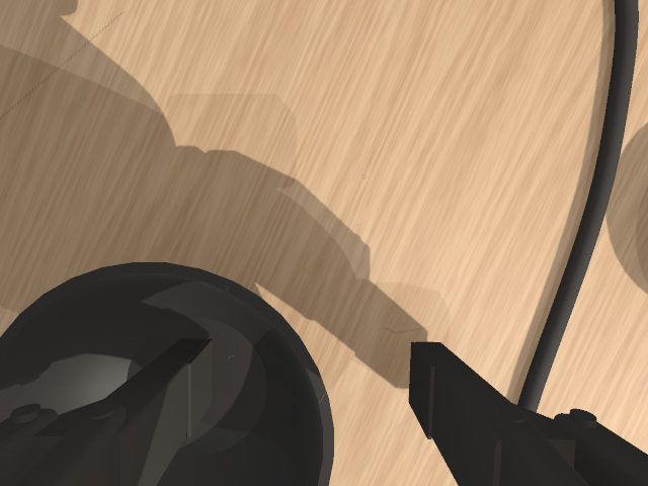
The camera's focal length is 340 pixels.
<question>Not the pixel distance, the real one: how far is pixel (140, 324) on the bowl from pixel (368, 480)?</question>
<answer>Roughly 10.3 centimeters.</answer>
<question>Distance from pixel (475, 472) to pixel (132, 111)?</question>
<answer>Roughly 15.1 centimeters.</answer>
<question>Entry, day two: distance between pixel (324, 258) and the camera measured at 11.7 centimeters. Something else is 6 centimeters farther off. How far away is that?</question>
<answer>17.7 centimeters.</answer>
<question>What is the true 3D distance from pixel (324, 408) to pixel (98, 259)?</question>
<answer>Roughly 9.1 centimeters.</answer>
